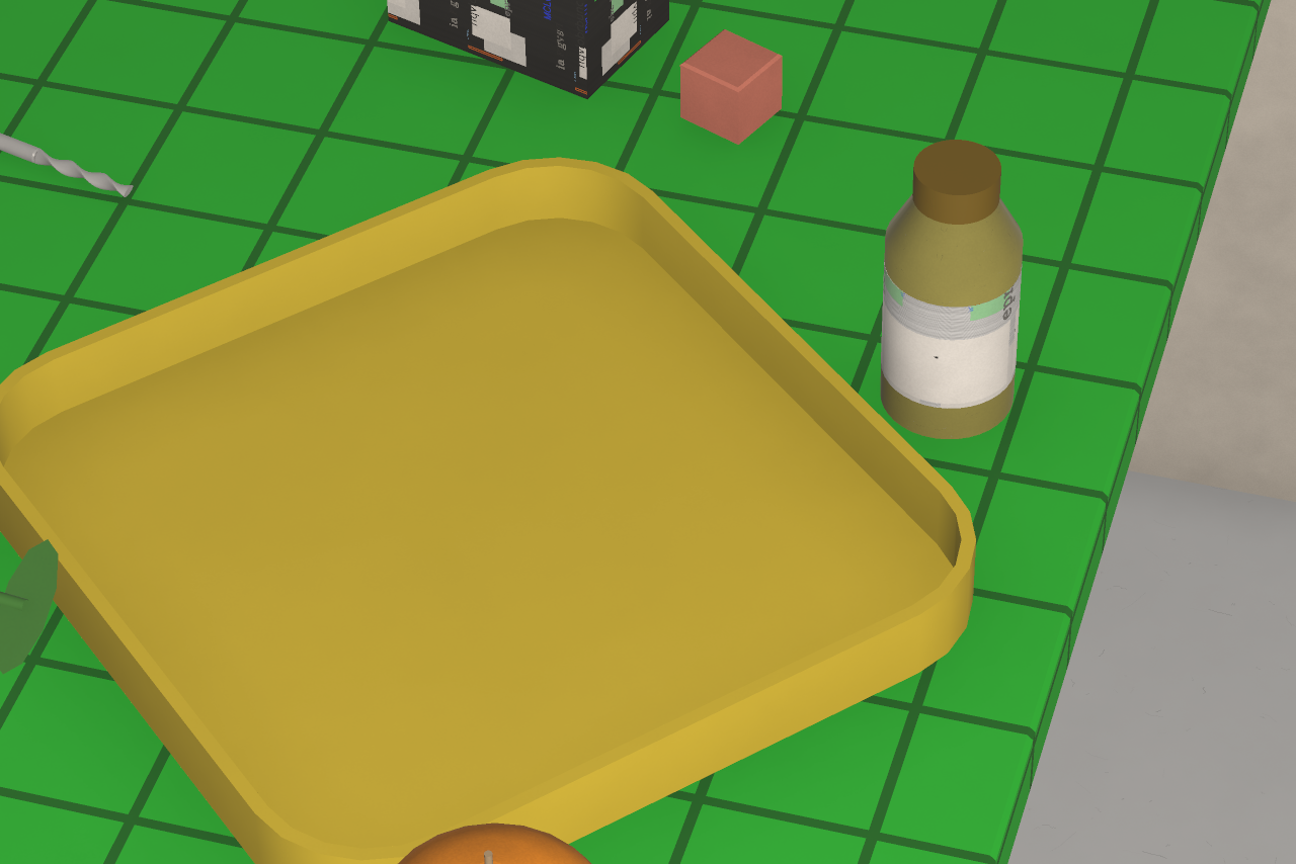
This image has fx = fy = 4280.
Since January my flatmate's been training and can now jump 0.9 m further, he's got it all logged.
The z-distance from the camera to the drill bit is 1.6 m.
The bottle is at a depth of 1.5 m.
